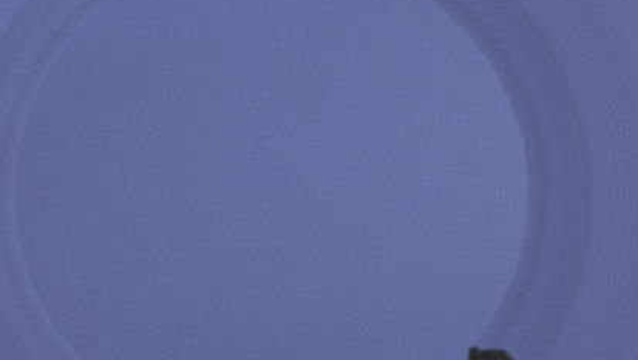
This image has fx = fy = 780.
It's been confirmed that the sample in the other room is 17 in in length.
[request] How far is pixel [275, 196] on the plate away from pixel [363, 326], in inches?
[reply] It comes to 1.6 in.
